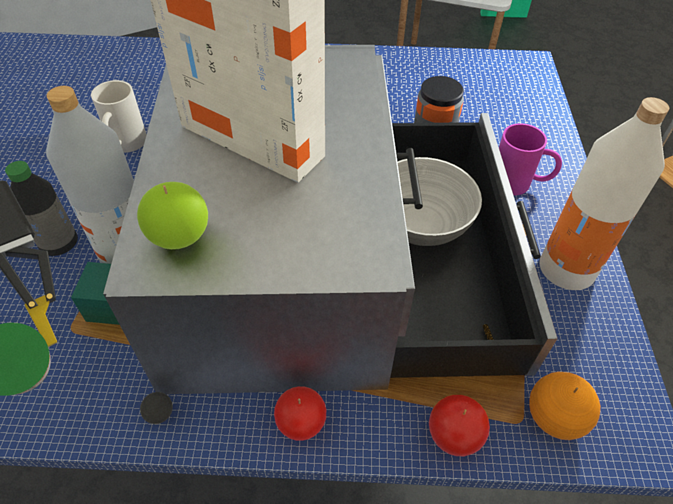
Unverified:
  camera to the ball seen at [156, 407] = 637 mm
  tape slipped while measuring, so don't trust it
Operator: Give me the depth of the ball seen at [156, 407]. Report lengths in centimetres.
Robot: ~71.4 cm
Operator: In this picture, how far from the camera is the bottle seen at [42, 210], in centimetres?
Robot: ~83.7 cm
